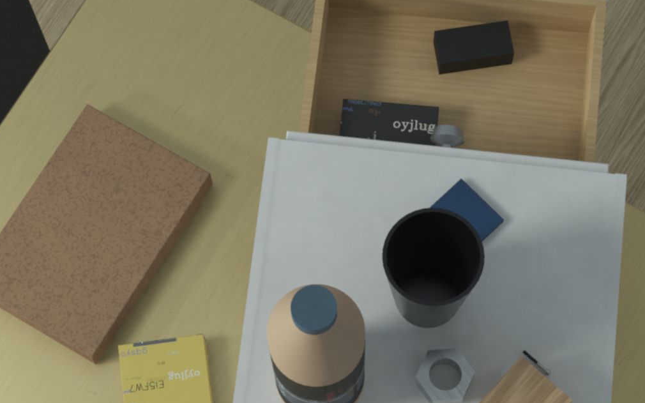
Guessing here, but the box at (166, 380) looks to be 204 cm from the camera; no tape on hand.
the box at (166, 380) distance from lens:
180 cm.
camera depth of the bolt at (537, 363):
137 cm.
